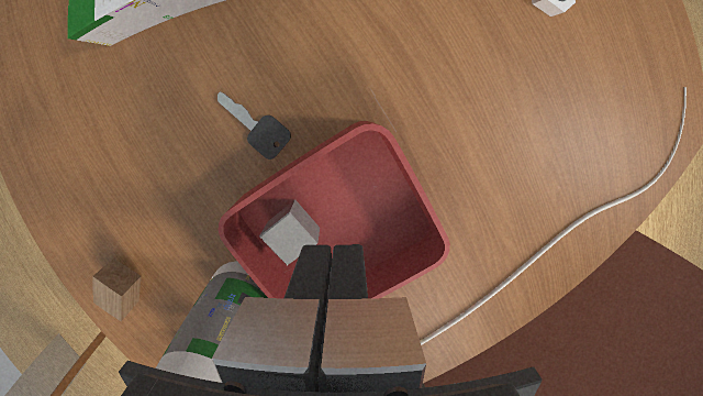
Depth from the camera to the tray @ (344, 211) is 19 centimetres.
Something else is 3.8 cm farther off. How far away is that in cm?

22.8 cm.

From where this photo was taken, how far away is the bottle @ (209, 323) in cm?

13.5 cm.

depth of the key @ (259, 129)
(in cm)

17.1 cm.

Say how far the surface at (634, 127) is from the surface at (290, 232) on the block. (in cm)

31.3 cm.

